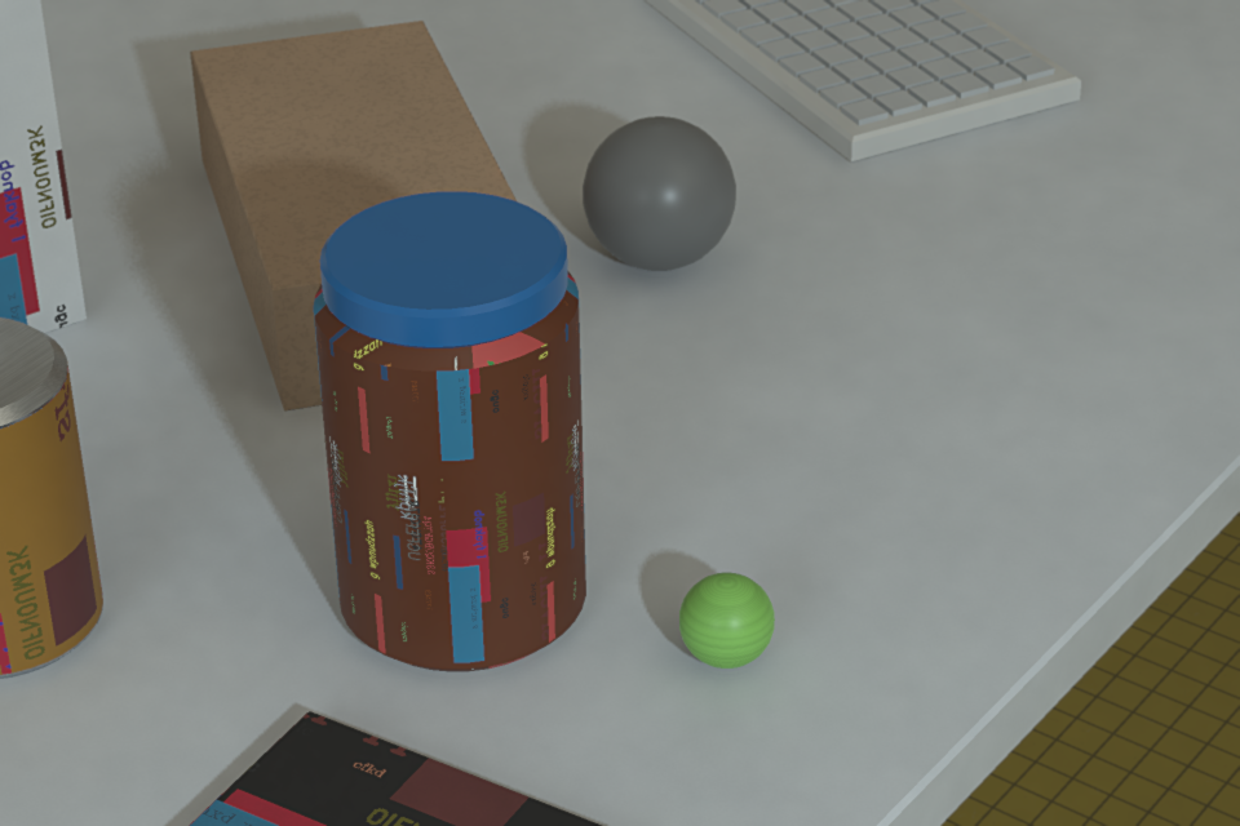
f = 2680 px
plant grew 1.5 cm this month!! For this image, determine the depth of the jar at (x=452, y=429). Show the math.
Real size ≈ 8.7 cm
Edge pixels: (326, 439), (581, 423)
Apparent size = sqrt((581 - 326)^2 + (439 - 423)^2) = 256 px
Depth = focal length * real size / apparent size = 2680 * 8.7 / 256 = 91.1 cm
